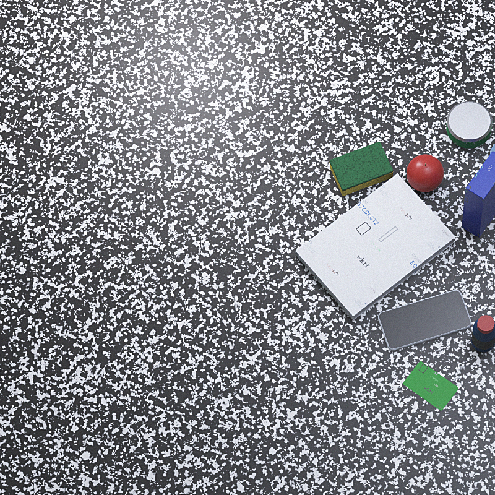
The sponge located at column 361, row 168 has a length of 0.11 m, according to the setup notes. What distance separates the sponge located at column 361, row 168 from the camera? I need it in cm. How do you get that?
Real span = 11.0 cm (given)
Endpoints: (334, 178), (387, 158)
Span in the image = √((387 - 334)² + (178 - 158)²) = 57 px
Focal length ≈ 1980 px
Distance = focal length × real span / span in the image = 1980 × 11.0 / 57 = 382.1 cm
